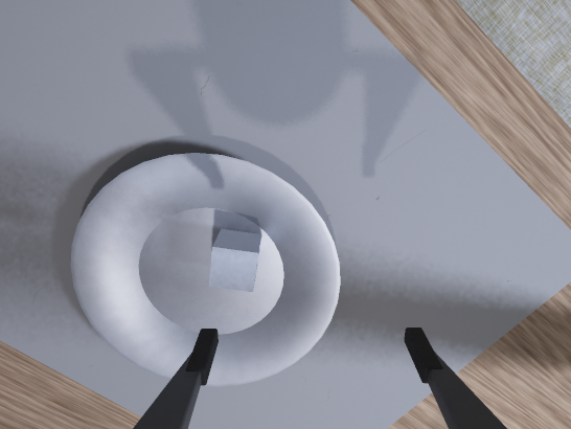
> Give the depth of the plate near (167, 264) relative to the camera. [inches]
10.2
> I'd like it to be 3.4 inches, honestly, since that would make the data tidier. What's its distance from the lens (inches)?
10.2
